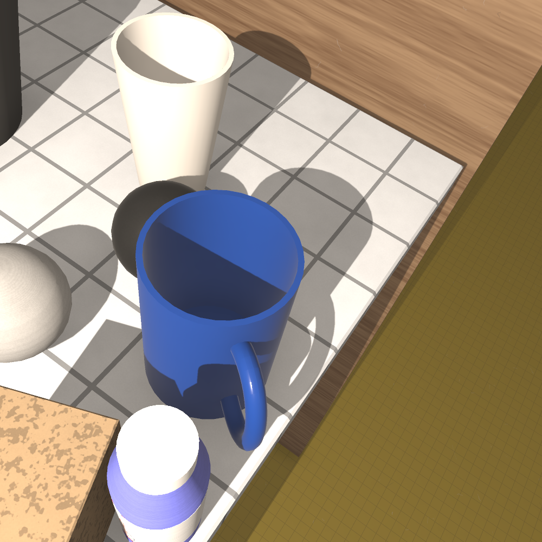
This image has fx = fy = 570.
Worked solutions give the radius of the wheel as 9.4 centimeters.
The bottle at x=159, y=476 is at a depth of 20.4 centimeters.
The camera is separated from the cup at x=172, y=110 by 33.7 centimeters.
